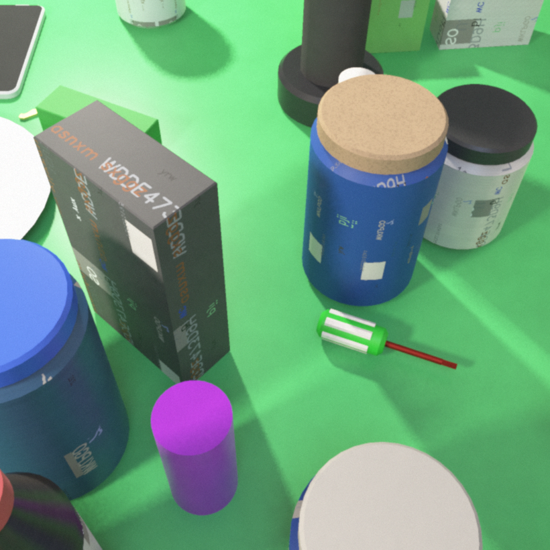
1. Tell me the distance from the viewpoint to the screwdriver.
17.8 in
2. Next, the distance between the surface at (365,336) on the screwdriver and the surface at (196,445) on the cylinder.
6.3 in
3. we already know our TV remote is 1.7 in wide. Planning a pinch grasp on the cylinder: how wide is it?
1.5 in
